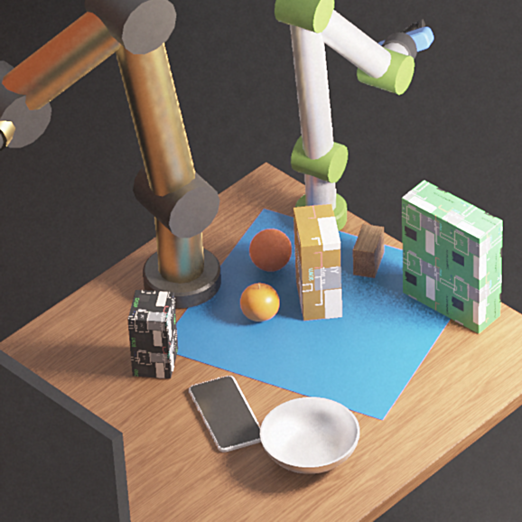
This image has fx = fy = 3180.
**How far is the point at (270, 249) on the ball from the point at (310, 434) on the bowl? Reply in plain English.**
I get 1.3 feet.

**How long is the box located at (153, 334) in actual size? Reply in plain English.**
0.5 feet.

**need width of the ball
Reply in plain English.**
Around 0.2 feet, I'd say.

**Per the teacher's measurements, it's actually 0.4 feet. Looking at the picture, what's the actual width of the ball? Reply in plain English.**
The stated value is 0.4 feet.

